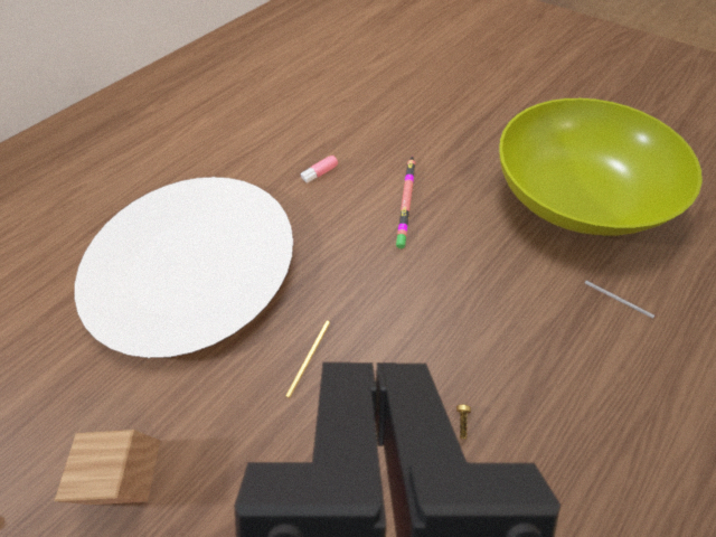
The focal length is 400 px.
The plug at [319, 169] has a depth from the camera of 48 cm.
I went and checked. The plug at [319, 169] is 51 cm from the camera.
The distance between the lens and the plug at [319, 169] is 51 cm.
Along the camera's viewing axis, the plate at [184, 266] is 45 cm out.
